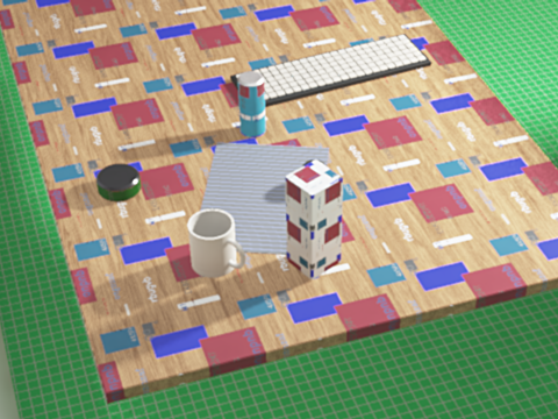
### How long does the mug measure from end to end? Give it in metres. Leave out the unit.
0.12

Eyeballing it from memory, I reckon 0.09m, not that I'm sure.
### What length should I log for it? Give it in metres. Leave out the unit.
0.12

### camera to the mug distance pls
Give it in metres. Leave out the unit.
1.95

